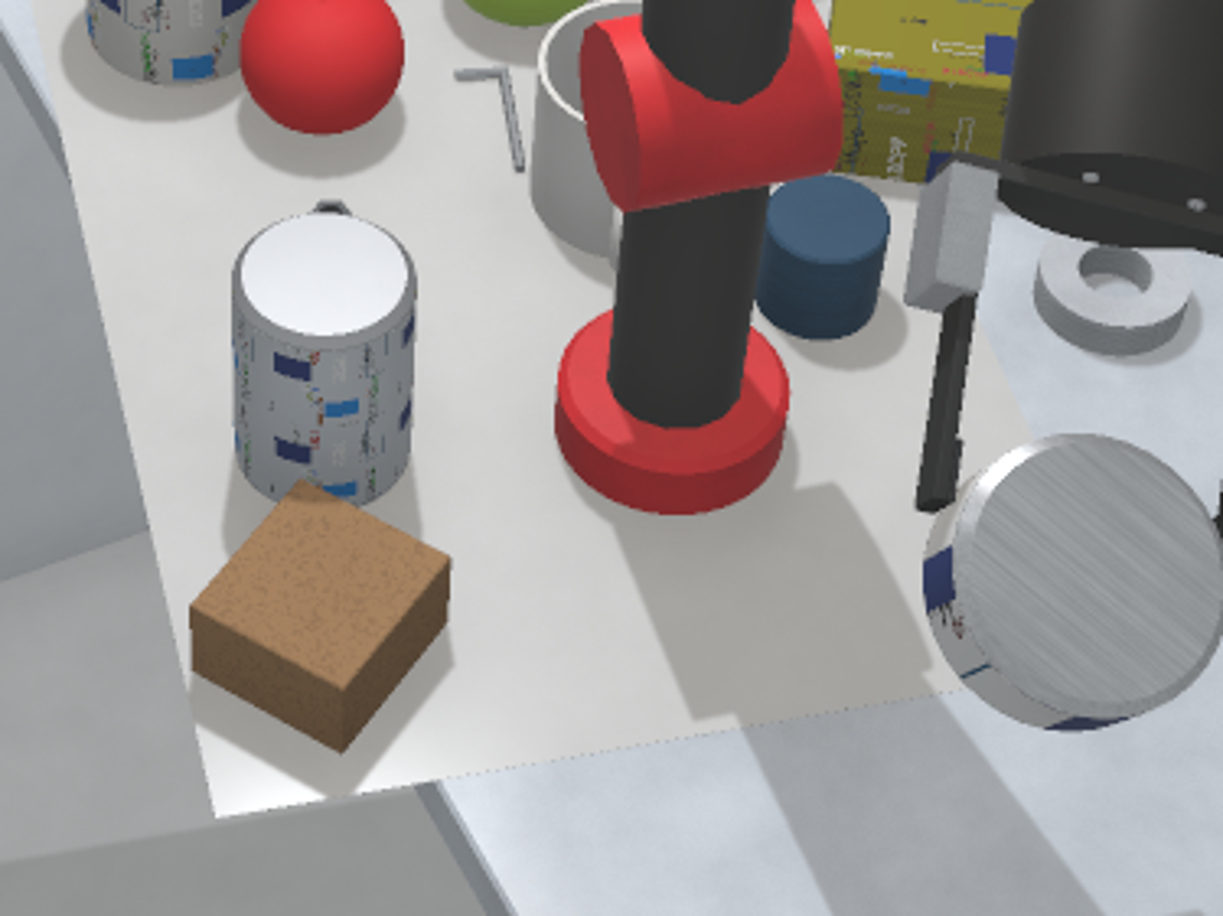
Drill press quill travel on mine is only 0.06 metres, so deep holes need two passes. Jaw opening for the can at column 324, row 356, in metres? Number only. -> 0.07
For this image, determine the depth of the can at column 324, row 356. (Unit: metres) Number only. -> 1.33
